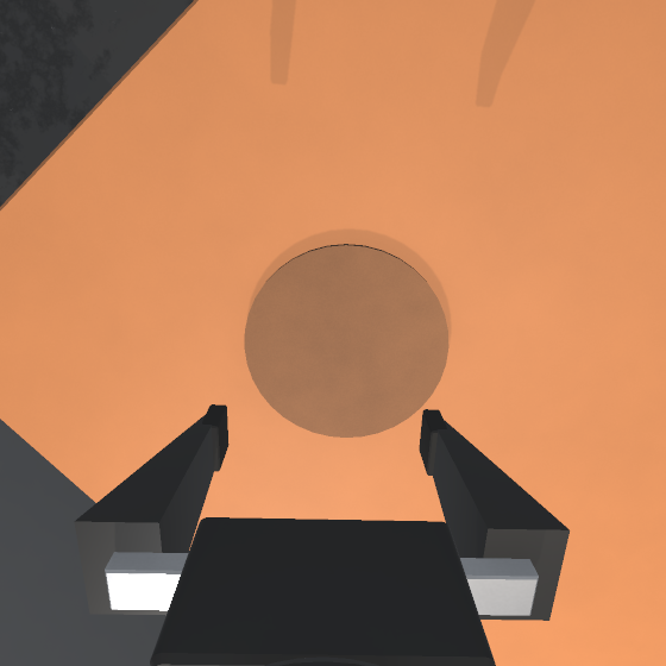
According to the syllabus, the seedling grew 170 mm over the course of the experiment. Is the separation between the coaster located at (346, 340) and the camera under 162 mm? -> No
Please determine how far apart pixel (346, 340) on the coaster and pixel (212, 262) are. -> Around 73 mm.
